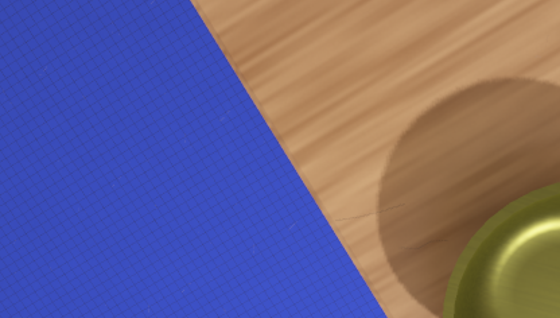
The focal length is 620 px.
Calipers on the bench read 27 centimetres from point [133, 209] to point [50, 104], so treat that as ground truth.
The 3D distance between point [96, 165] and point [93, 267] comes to 22 centimetres.
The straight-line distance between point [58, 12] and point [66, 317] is 64 centimetres.
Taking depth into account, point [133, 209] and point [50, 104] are 27 centimetres apart.
